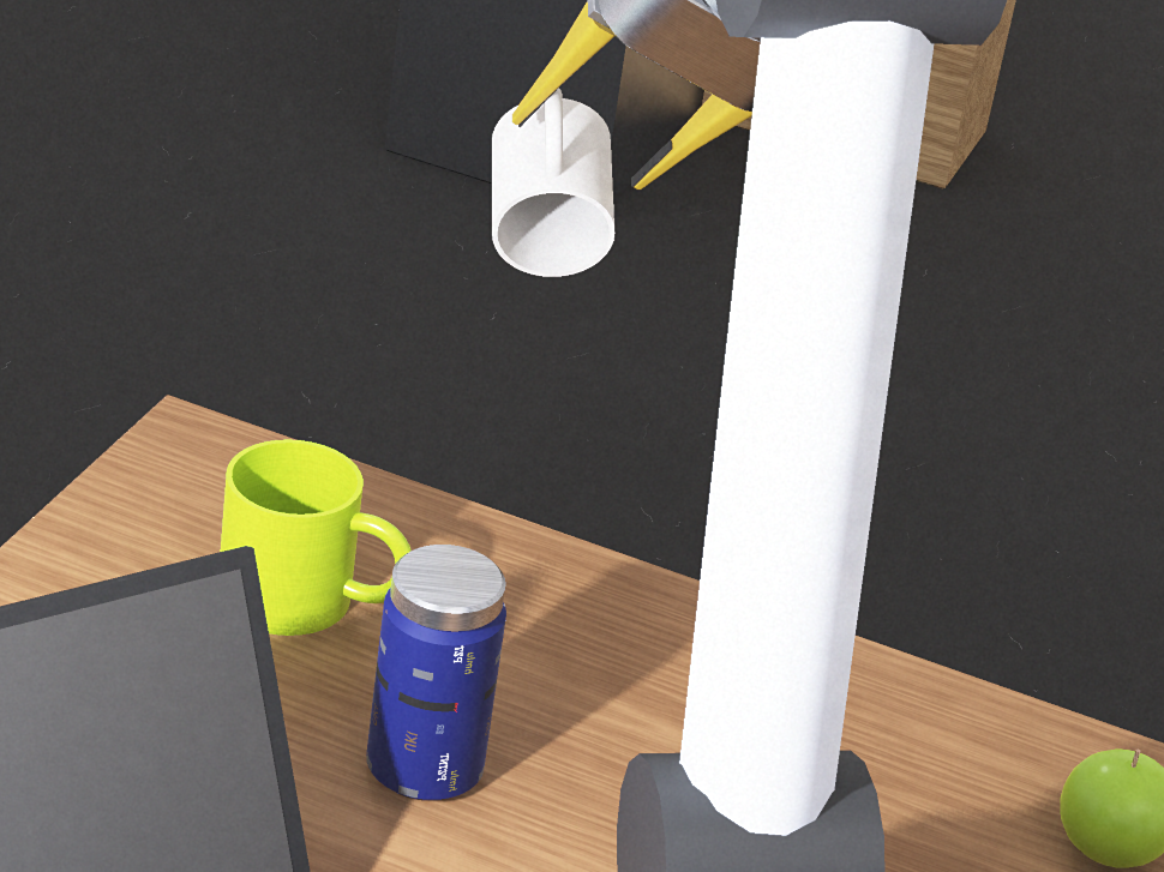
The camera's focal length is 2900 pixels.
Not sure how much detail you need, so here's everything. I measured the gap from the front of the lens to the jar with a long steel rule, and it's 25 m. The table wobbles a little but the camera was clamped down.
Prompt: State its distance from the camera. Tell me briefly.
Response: 25 m can't be right. It looks like about 1.43 m.

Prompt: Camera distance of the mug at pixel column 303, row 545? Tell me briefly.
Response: Approximately 1.56 m.

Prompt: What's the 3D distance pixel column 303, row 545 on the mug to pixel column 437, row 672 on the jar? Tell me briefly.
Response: That's roughly 0.15 m.

